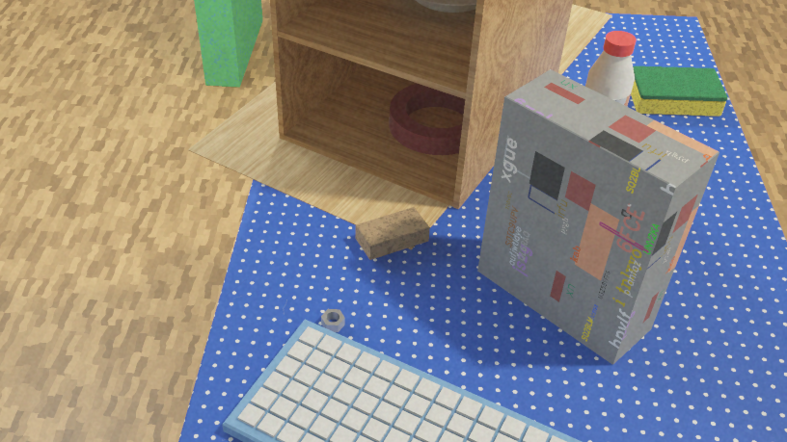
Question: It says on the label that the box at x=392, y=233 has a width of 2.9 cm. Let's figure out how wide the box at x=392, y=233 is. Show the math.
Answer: Physical span: about 2.9 cm (as stated)
So the width is 2.9 cm.
